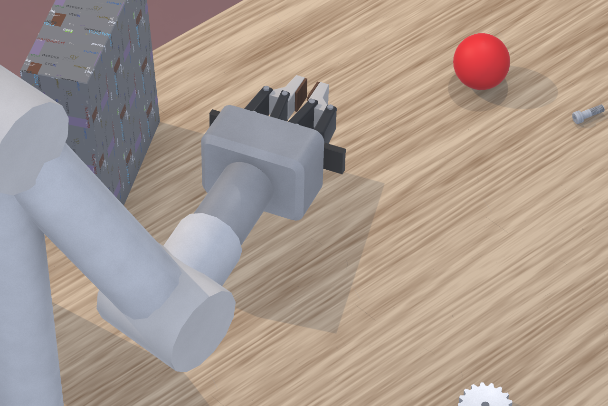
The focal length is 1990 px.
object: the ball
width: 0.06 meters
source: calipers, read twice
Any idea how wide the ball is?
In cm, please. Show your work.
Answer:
Real size = 6.0 cm (as stated)
There's nothing to calculate: the width is 6.0 cm.
